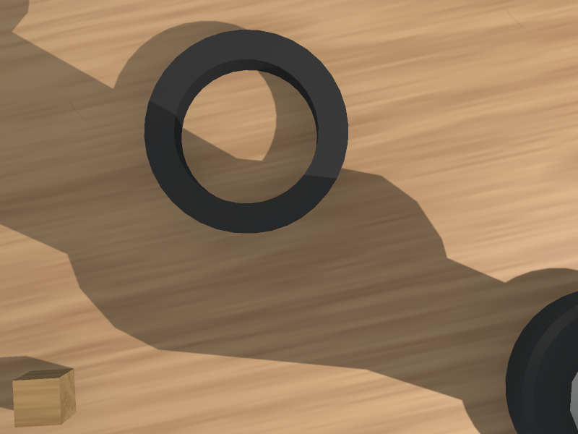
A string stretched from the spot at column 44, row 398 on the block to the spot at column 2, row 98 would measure 16.7 centimetres.
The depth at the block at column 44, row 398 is 34.9 centimetres.
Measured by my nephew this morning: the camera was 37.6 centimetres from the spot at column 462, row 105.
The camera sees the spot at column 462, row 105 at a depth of 37.6 centimetres.
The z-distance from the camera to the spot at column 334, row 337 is 37.3 centimetres.
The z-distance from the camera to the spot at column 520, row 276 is 37.4 centimetres.
